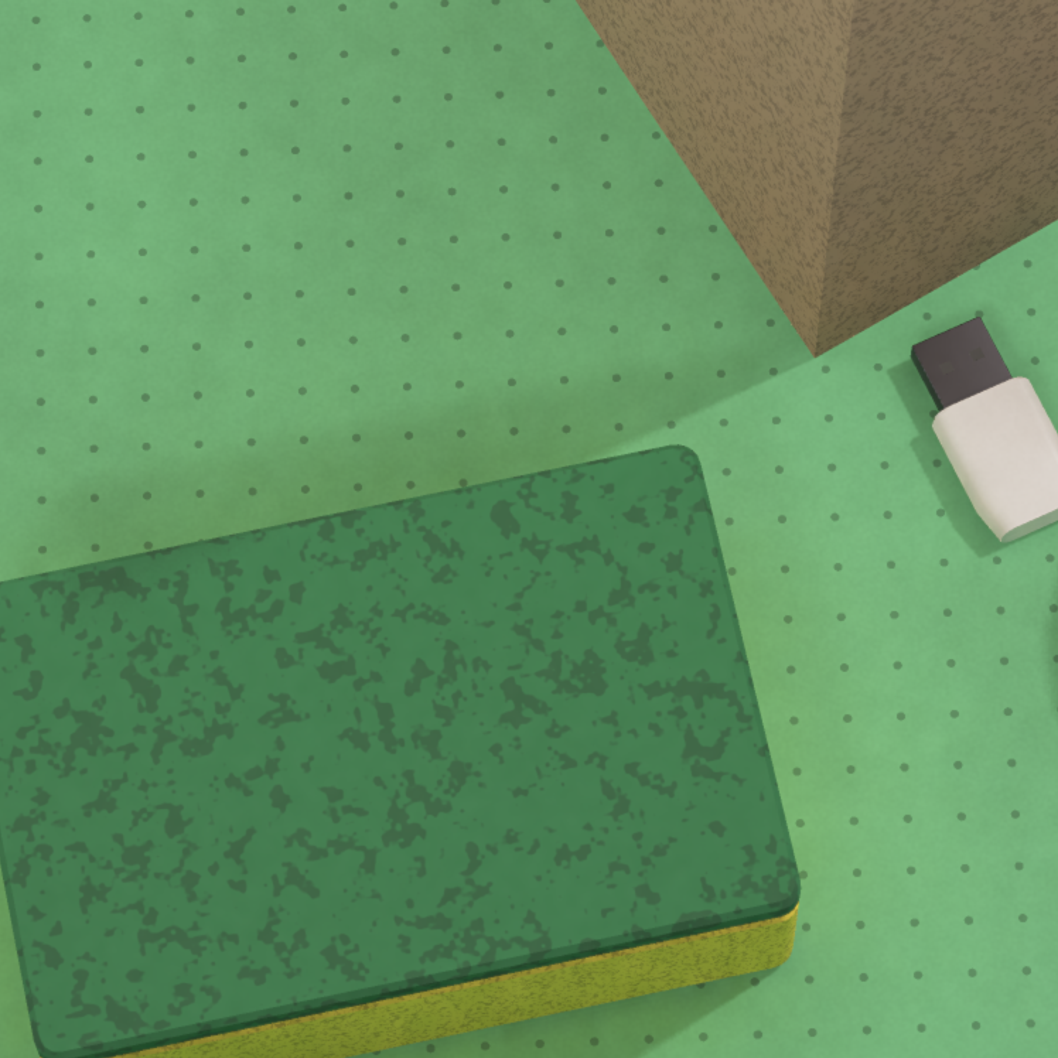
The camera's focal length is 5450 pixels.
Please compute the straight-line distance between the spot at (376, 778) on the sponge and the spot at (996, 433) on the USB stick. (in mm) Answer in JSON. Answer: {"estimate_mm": 118}
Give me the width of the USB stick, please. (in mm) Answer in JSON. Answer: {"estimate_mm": 16}
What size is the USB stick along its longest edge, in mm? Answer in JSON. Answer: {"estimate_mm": 35}
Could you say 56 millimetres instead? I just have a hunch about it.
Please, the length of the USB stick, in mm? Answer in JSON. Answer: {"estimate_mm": 35}
